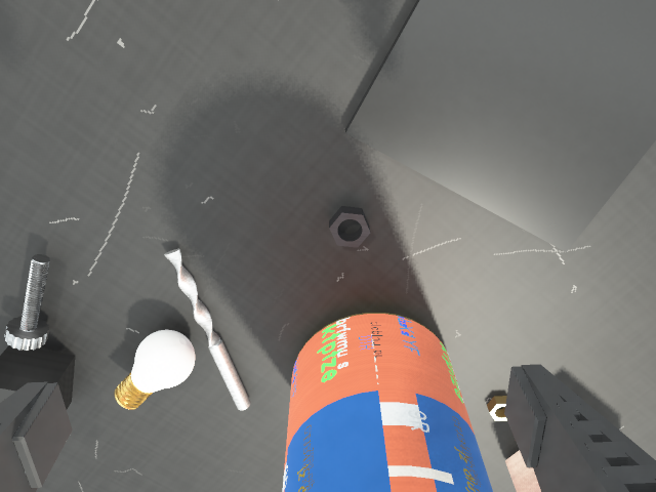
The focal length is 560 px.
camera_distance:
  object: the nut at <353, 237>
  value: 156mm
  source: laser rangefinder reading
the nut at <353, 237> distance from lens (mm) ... 156
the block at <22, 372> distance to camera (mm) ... 165
